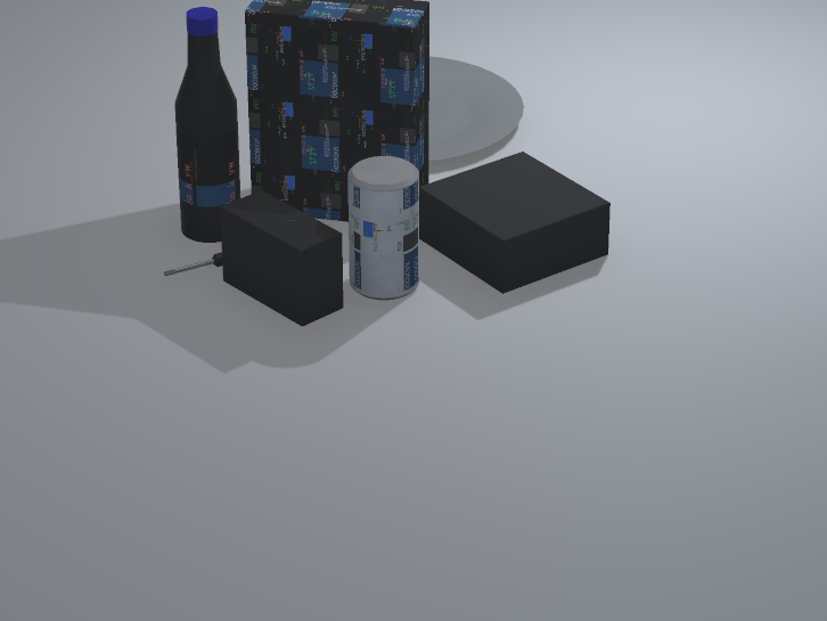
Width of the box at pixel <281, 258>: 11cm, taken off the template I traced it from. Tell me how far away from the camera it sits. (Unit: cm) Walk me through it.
True size = 11.0 cm (given)
Opposite edges: (258, 300), (304, 214)
Size in the image = √((304 - 258)² + (300 - 214)²) = 98 px
Focal length ≈ 2600 px
Depth = focal length · true size / size in the image = 2600 · 11.0 / 98 = 291.8 cm
